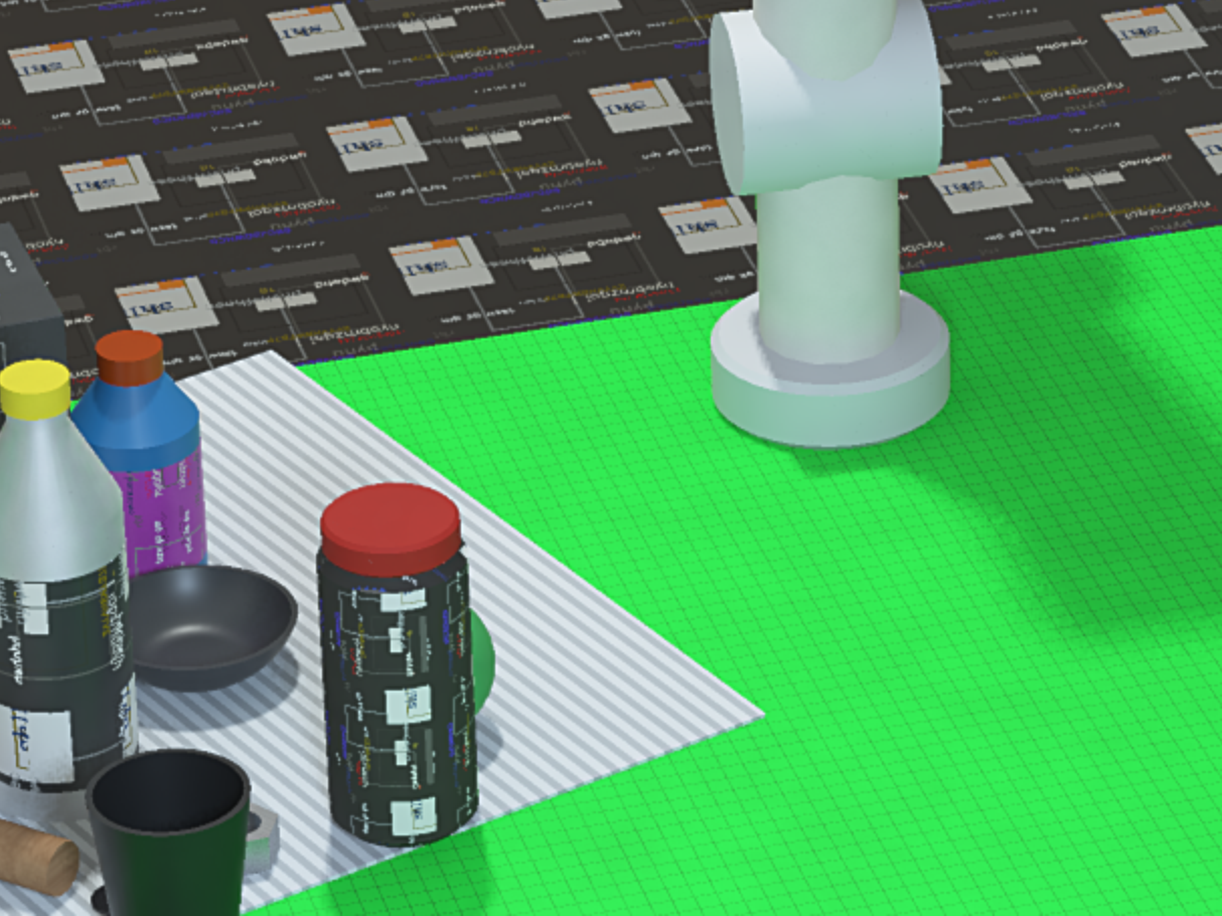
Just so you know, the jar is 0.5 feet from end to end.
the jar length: 0.5 feet
